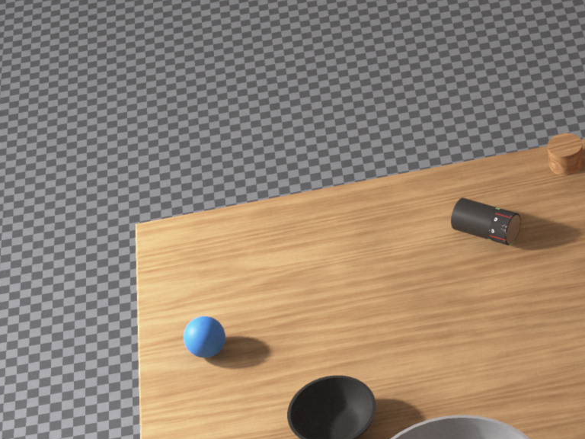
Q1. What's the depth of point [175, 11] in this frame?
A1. 3.51 m

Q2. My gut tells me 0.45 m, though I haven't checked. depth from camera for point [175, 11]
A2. 3.51 m

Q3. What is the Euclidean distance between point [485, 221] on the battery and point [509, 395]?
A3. 0.2 m

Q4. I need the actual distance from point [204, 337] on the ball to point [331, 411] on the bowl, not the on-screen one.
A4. 0.15 m

